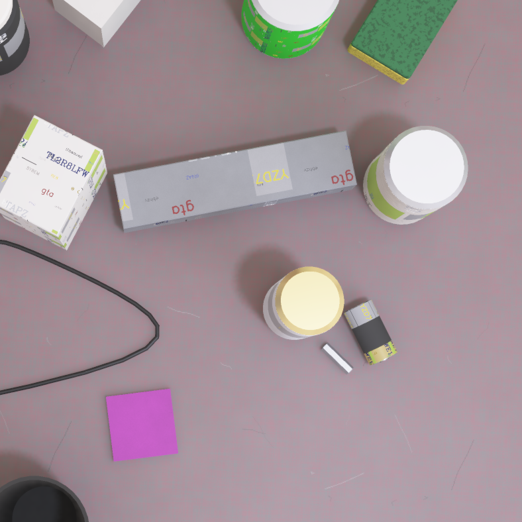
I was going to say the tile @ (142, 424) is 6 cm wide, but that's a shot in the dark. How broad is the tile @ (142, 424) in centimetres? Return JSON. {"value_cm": 5.4}
